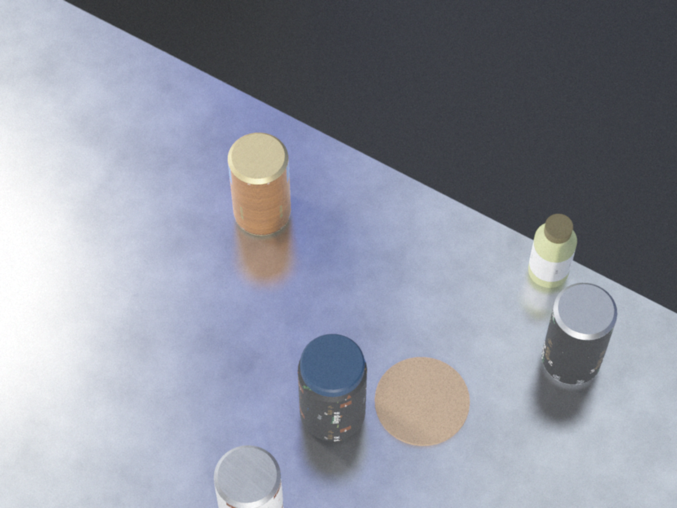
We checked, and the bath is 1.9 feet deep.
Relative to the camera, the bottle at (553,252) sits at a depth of 5.9 feet.
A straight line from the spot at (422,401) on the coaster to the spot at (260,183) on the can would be 1 foot long.
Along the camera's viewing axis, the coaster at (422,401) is 5.9 feet out.
